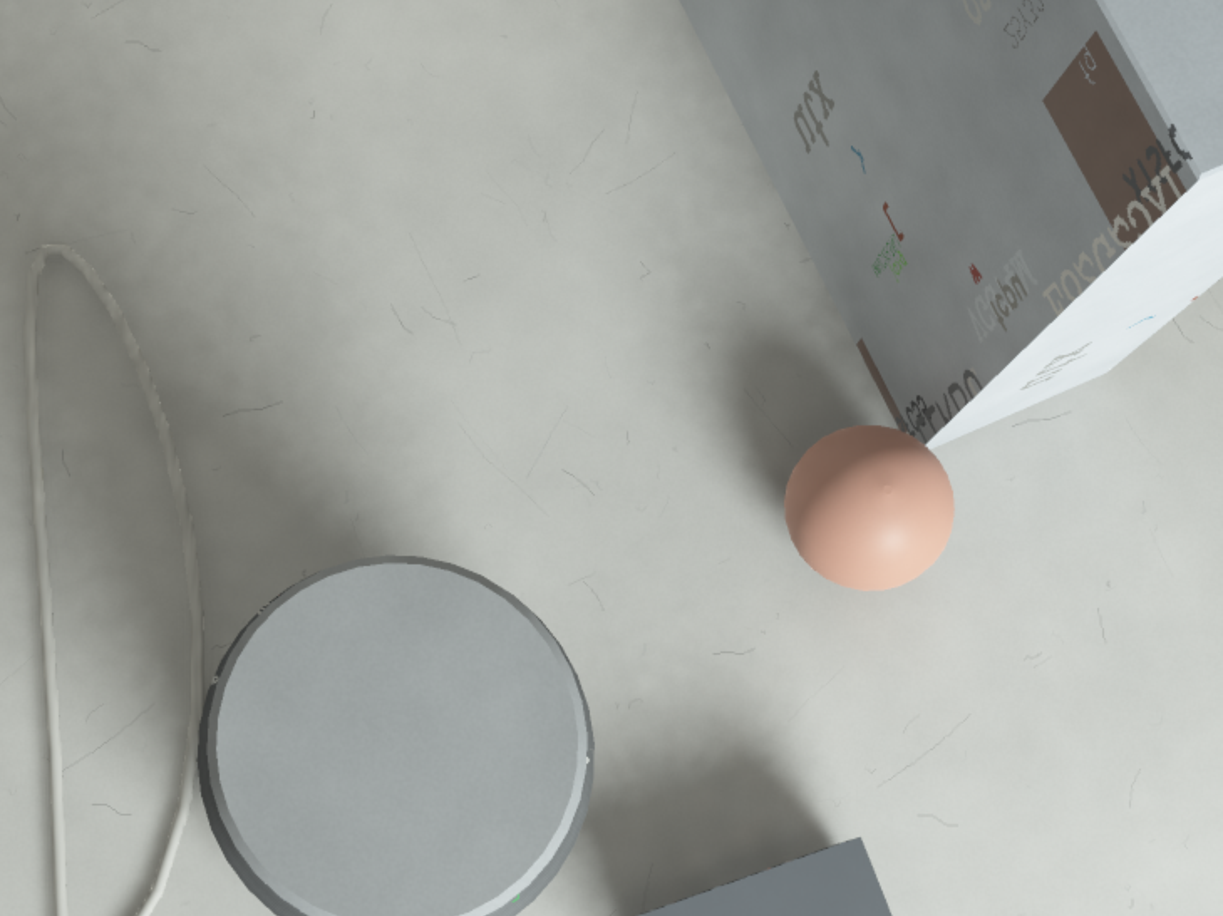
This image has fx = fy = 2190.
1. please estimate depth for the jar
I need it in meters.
0.431 m
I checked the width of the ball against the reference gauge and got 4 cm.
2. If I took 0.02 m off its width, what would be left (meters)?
0.02 m
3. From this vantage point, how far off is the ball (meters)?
0.521 m
